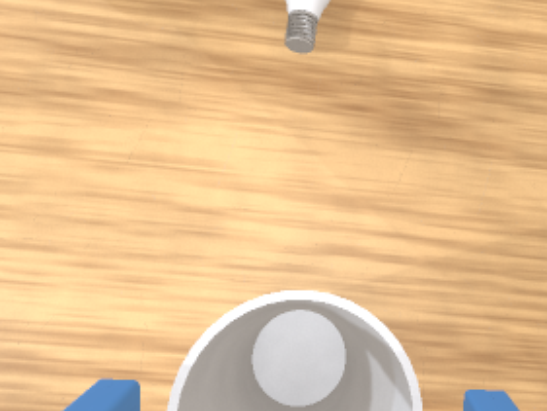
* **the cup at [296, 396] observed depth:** 231 mm
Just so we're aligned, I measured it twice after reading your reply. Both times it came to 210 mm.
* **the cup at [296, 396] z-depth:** 210 mm
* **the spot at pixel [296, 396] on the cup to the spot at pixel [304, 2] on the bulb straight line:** 191 mm
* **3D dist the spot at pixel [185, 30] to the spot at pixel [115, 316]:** 149 mm
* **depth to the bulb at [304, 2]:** 220 mm
